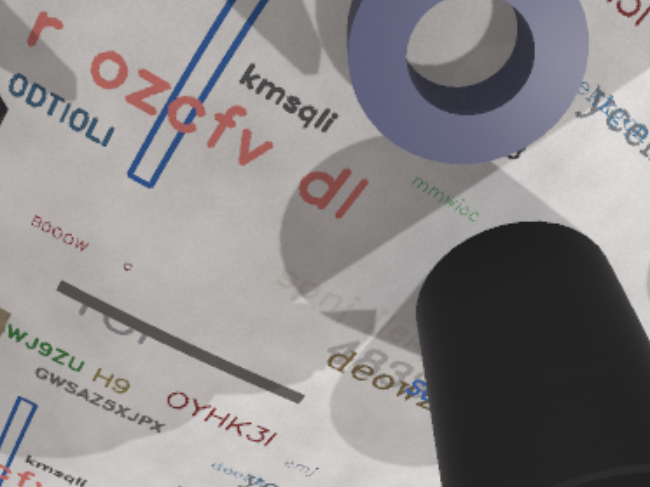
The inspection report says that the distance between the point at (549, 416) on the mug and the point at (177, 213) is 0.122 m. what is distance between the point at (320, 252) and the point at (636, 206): 0.101 m
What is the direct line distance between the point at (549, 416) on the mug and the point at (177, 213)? 0.122 m
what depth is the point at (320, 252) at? 0.219 m
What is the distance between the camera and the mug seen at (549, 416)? 0.151 m
